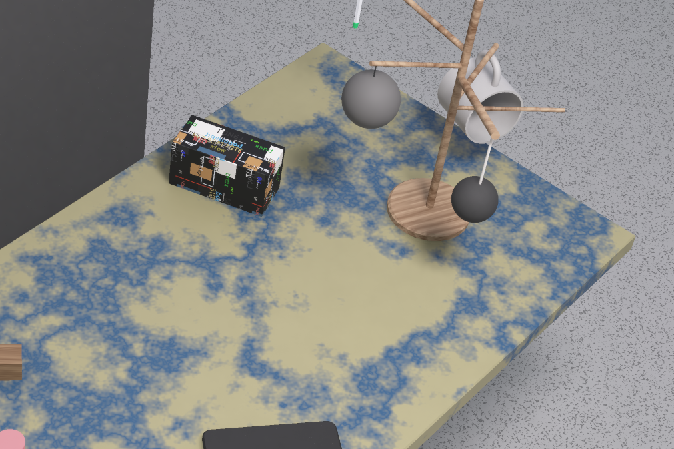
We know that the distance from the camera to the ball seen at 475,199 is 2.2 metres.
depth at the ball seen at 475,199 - 2.2 metres
